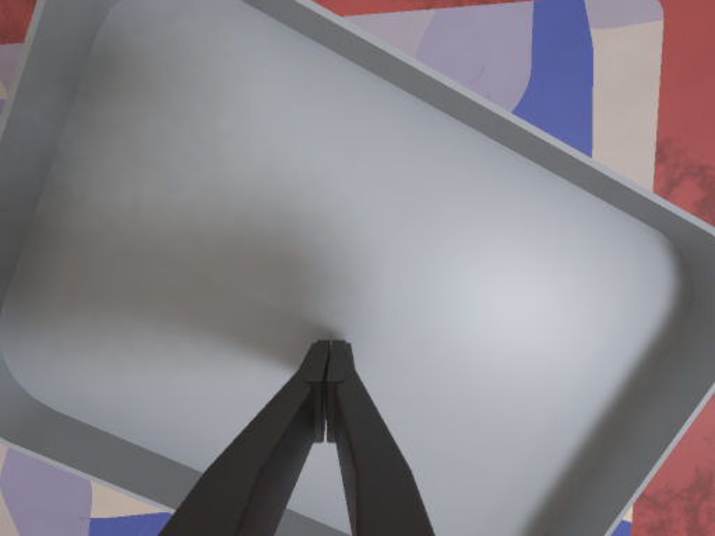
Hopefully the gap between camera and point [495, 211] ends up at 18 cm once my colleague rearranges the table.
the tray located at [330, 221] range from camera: 14.3 cm
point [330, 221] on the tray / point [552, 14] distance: 12.4 cm
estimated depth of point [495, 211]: 14.3 cm
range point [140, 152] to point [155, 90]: 2.6 cm
